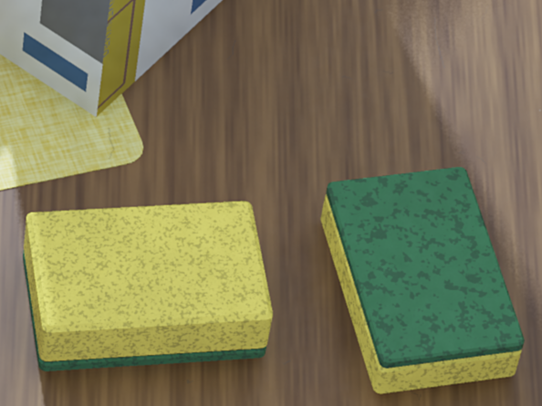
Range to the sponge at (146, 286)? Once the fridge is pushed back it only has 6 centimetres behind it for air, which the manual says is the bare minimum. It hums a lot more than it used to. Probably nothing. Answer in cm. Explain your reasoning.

Real span ≈ 6.7 cm
Opposite edges: (142, 206), (152, 364)
Apparent span = √((152 − 142)² + (364 − 206)²) = 158 px
Focal length ≈ 3530 px
Depth = focal length × real span / apparent span = 3530 × 6.7 / 158 = 149.7 cm
